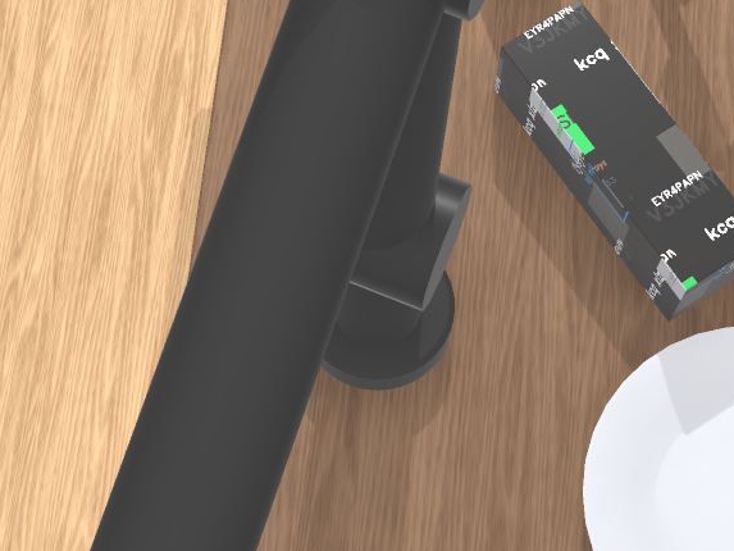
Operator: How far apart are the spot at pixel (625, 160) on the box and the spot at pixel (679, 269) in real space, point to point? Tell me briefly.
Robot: approx 0.082 meters
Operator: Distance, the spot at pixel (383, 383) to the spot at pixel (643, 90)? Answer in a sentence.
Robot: I get 0.263 meters.
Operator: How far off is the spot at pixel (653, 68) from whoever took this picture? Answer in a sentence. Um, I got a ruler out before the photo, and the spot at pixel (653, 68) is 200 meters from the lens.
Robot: That 200 meters doesn't fit this picture. I'd estimate 1.255 meters.
